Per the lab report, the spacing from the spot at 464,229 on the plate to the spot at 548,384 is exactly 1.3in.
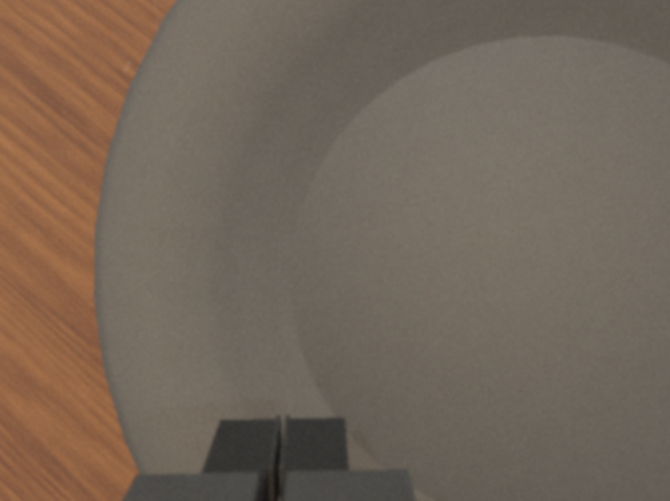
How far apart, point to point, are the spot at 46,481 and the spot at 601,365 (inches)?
5.3in
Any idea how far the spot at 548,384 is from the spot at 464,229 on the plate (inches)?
1.3in
